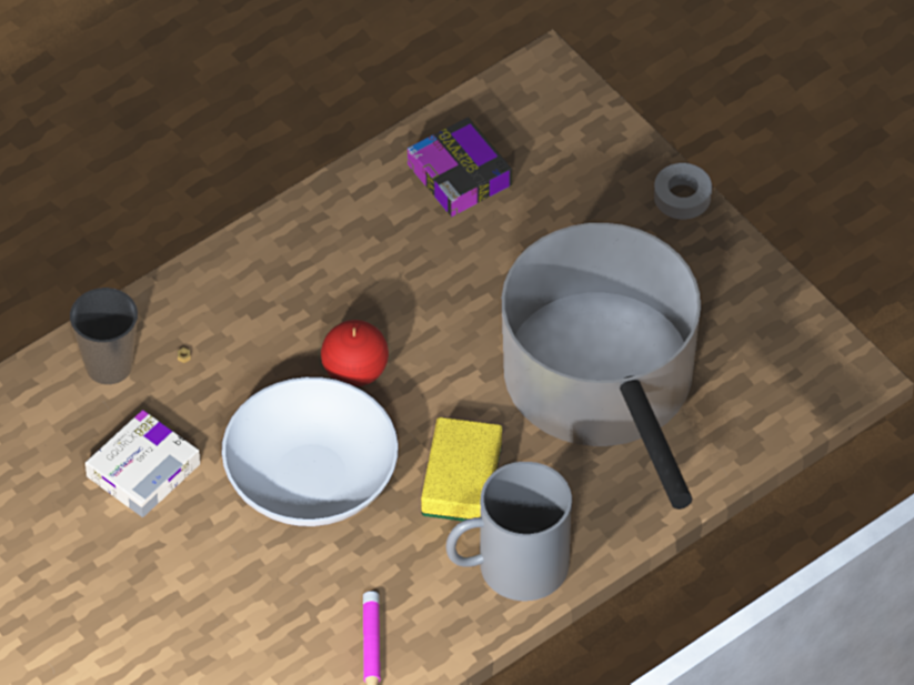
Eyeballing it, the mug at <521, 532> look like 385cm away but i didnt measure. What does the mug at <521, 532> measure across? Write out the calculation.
Depth ~ 462.7 cm
Edges: (481, 501), (569, 561)
Apparent span = sqrt((569 - 481)**2 + (561 - 501)**2) = 107 px
Focal length ~ 4700 px
True span = depth * apparent span / focal length = 462.7 * 107 / 4700 = 10.5 cm
